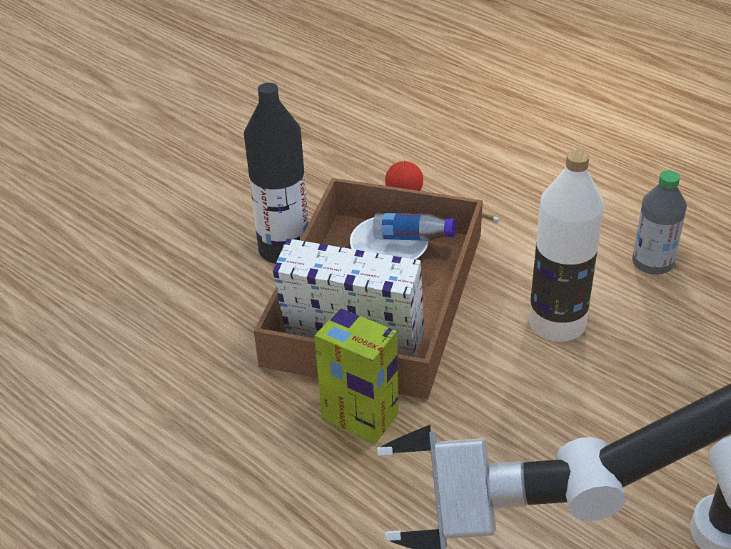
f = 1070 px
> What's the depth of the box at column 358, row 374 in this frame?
1.41 m.
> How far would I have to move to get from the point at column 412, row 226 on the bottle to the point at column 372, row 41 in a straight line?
0.72 m.
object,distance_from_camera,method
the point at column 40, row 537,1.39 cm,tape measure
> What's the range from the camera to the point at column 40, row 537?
About 1.39 m, going by the photo. Is 1.39 cm a typo?
